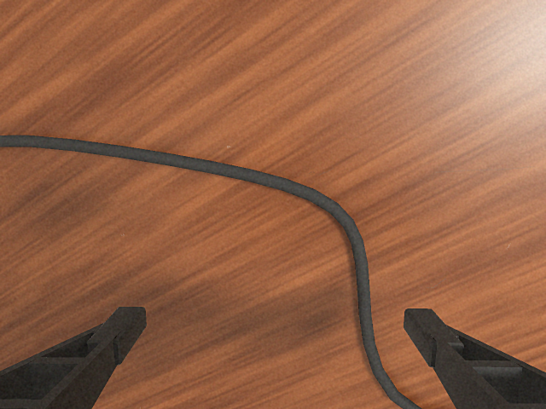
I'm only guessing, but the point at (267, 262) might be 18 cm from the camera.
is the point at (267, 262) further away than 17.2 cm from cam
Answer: no
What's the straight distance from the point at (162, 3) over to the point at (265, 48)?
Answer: 4.2 cm
